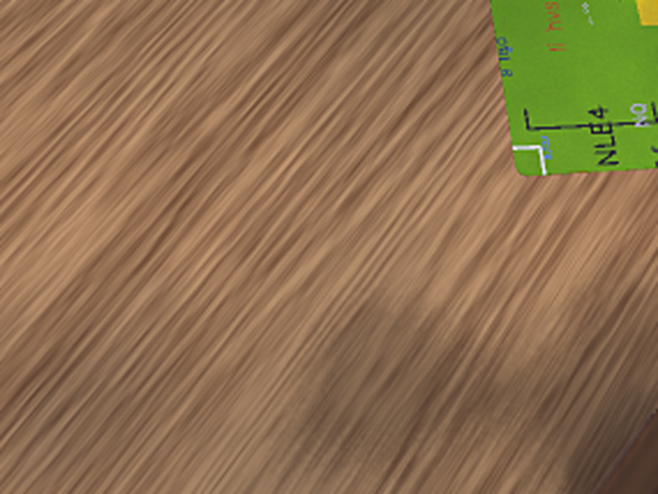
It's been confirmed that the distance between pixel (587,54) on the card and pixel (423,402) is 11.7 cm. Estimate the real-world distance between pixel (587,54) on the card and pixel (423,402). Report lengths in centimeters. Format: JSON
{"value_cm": 11.7}

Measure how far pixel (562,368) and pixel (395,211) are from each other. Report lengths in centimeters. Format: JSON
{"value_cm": 6.1}

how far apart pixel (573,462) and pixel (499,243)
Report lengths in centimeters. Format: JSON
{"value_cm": 6.1}

